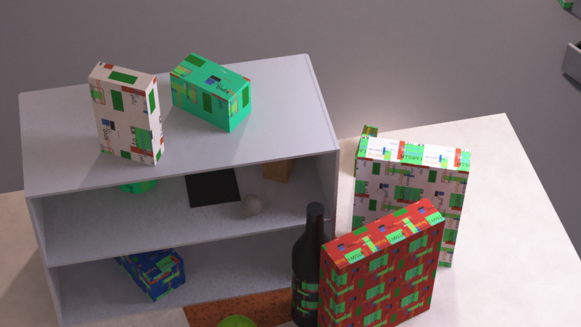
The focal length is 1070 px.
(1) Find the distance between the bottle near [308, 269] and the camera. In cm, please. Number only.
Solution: 183
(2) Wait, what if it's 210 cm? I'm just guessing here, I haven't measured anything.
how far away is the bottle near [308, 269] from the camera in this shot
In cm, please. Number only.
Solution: 183
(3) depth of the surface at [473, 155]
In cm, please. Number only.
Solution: 226
